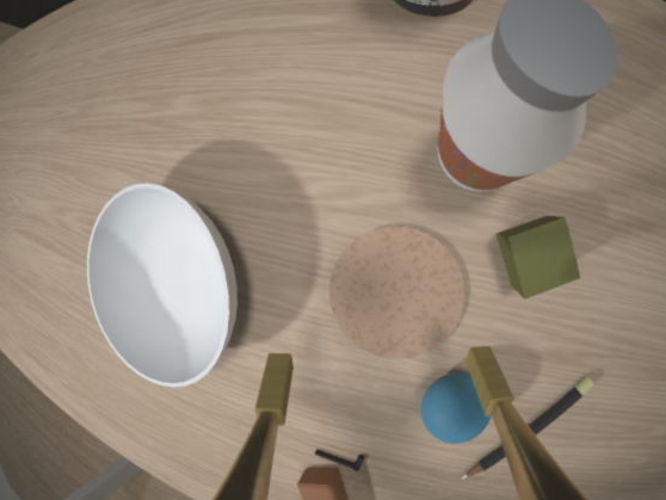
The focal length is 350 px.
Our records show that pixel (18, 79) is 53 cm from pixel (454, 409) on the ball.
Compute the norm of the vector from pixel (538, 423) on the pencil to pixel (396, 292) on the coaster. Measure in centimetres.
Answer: A string stretched from pixel (538, 423) on the pencil to pixel (396, 292) on the coaster would measure 11 centimetres.
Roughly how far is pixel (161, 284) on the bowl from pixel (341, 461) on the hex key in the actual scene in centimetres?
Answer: In the real scene, pixel (161, 284) on the bowl and pixel (341, 461) on the hex key are separated by 16 centimetres, point to point.
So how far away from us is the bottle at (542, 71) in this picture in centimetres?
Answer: The range from the camera to the bottle at (542, 71) is 4.5 centimetres.
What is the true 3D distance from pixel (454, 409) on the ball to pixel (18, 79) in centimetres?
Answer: Measured in 3D, the distance from pixel (454, 409) on the ball to pixel (18, 79) is 53 centimetres.
